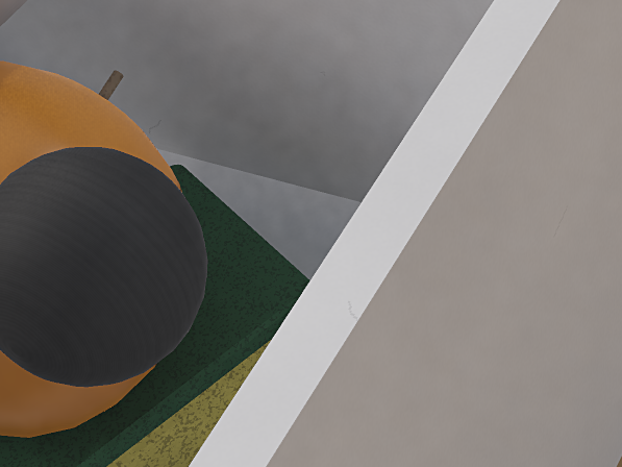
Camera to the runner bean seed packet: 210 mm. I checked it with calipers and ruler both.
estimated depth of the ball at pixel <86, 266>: 286 mm
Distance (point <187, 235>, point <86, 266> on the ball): 21 mm
